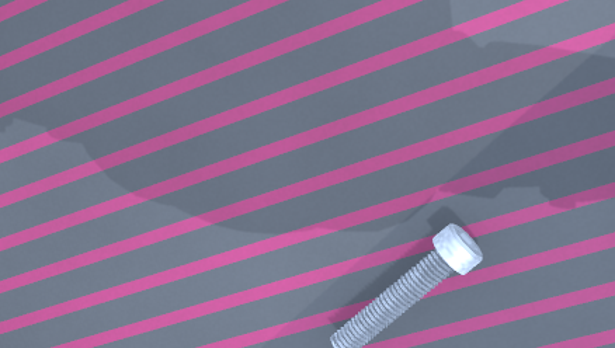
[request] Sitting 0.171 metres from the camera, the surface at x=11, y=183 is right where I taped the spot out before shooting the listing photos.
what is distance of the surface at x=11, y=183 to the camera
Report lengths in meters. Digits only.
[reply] 0.171
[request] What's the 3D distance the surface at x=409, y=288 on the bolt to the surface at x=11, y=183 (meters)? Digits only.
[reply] 0.083
